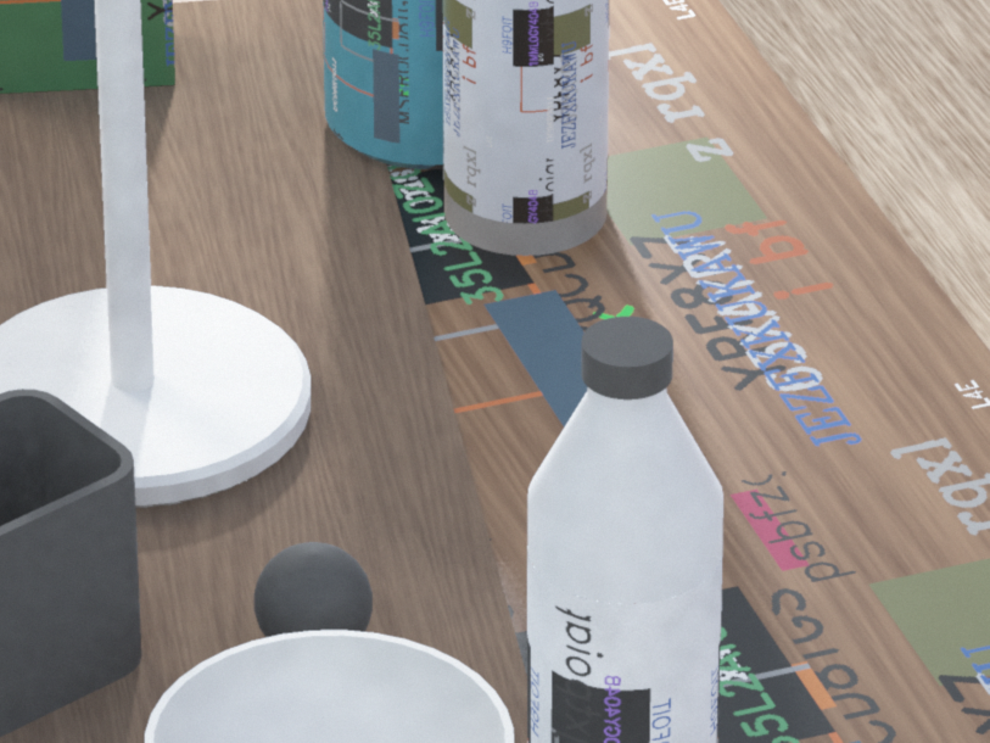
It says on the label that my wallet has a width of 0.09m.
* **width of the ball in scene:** 0.04m
